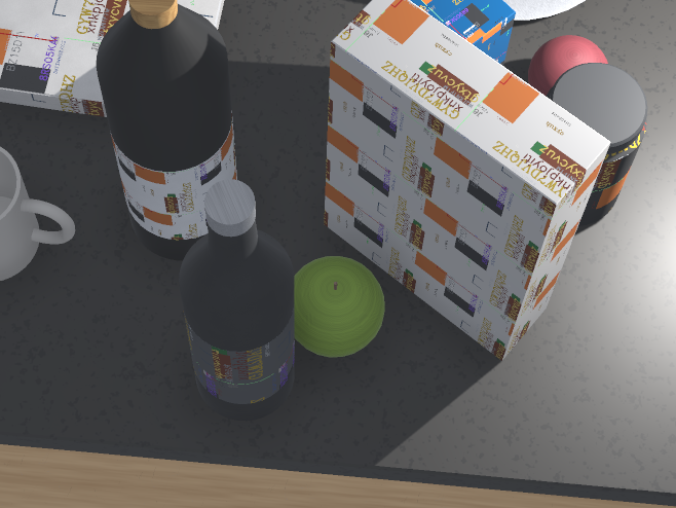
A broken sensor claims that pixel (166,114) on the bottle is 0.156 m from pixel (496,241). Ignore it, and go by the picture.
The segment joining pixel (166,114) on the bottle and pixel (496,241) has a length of 0.236 m.
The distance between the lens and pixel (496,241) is 1.038 m.
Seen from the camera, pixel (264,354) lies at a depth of 1.051 m.
